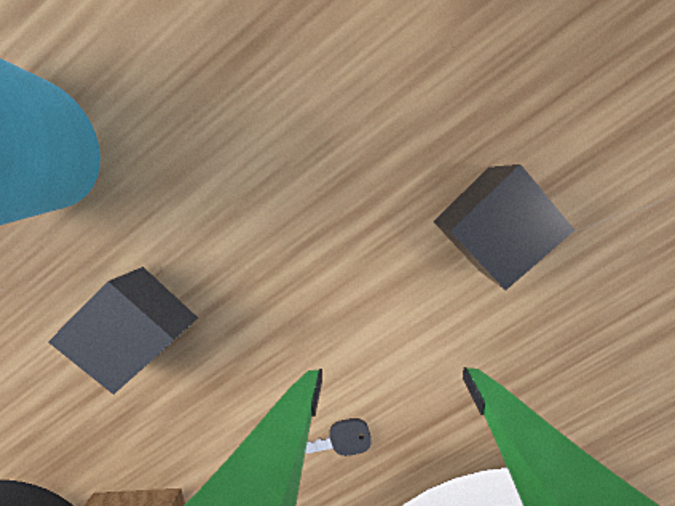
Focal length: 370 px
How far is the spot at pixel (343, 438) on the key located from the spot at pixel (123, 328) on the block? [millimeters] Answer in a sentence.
Measured in 3D, the distance from the spot at pixel (343, 438) on the key to the spot at pixel (123, 328) on the block is 124 mm.
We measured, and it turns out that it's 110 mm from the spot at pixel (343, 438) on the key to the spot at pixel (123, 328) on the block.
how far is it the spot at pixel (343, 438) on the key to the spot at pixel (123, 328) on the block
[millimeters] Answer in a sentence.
From the spot at pixel (343, 438) on the key to the spot at pixel (123, 328) on the block it is 110 mm.
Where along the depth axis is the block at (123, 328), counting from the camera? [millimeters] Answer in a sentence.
The block at (123, 328) has a depth from the camera of 147 mm.
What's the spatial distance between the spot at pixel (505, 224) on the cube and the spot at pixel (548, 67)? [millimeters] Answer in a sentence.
The straight-line distance between the spot at pixel (505, 224) on the cube and the spot at pixel (548, 67) is 66 mm.
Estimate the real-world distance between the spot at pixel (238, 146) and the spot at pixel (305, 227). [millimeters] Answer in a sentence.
Taking depth into account, the spot at pixel (238, 146) and the spot at pixel (305, 227) are 40 mm apart.
